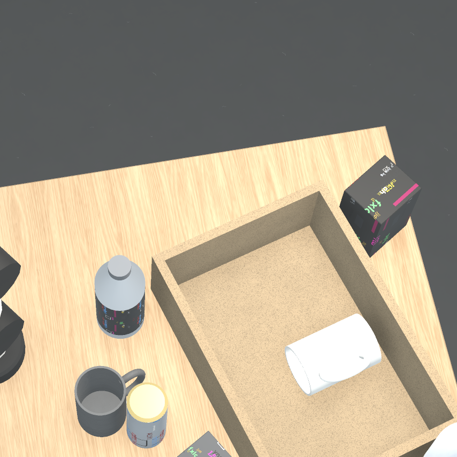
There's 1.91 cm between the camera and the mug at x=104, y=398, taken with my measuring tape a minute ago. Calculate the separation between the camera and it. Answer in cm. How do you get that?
1.91 cm can't be right, so I'll go by the picture.
Physical size ≈ 7.6 cm
Edge pixels: (76, 383), (126, 406)
Size in the image = sqrt((126 - 76)^2 + (406 - 383)^2) = 55 px
Focal length ≈ 1470 px
Distance = focal length * physical size / size in the image = 1470 * 7.6 / 55 = 203.1 cm
